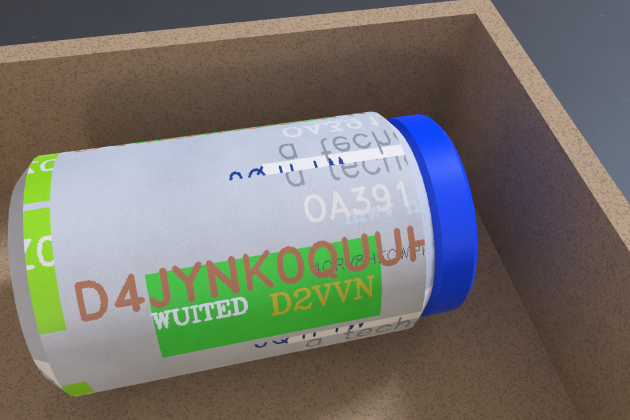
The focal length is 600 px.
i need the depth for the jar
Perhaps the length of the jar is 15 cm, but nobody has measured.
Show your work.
Real span ≈ 13.9 cm
Edges: (12, 285), (470, 193)
Span in the image = √((470 - 12)² + (285 - 193)²) = 467 px
Depth = focal length · real span / span in the image = 600 · 13.9 / 467 = 17.9 cm
